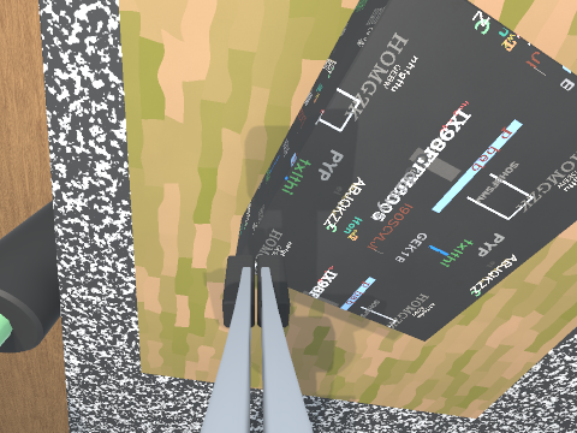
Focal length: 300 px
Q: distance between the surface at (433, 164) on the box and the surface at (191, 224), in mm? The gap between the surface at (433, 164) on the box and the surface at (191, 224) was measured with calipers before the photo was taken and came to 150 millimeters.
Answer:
The answer is 150 millimeters.
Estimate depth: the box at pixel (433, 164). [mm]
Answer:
Depth: 137 millimeters.
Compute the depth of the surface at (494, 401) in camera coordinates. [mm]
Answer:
334 millimeters.
